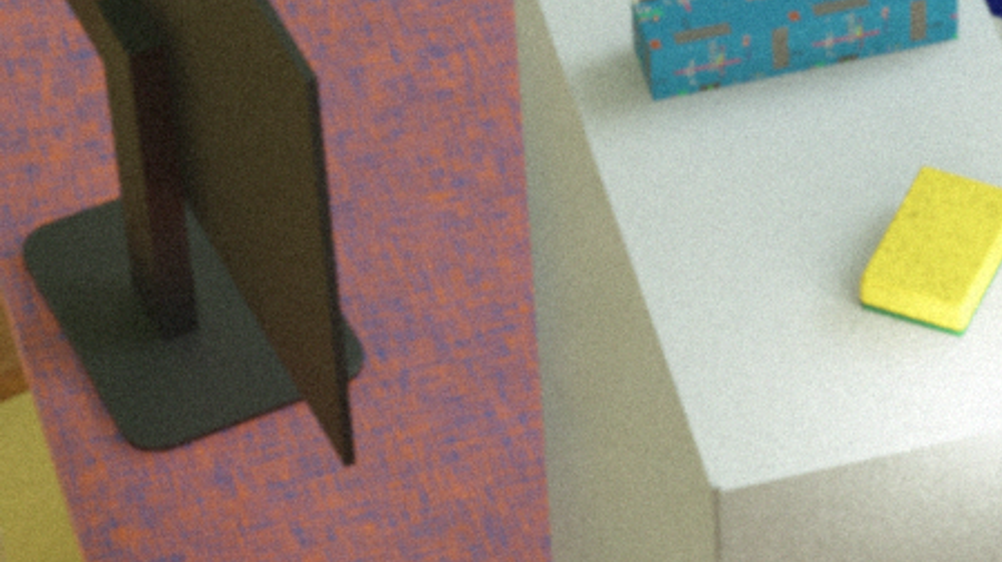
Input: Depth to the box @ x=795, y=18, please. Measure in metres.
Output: 3.71 m
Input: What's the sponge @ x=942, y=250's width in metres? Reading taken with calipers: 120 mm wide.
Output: 0.12 m
